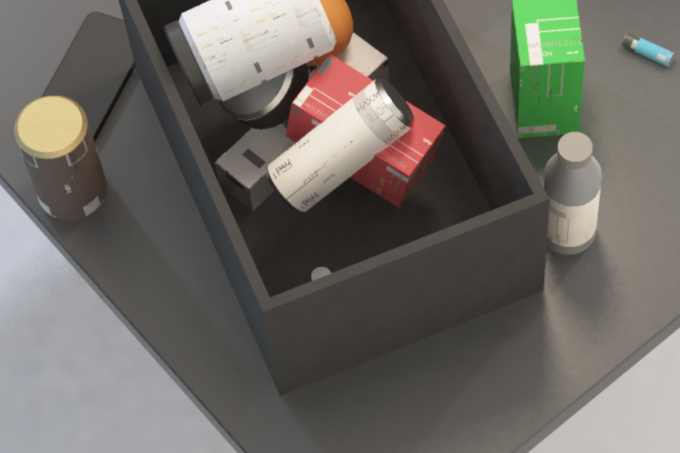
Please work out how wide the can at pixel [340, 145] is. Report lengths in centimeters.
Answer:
5 cm.
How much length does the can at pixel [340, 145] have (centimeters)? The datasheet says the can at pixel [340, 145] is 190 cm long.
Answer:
That 190 cm doesn't fit this picture. I'd estimate 14 cm.
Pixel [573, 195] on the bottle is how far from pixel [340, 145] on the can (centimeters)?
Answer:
21 cm.
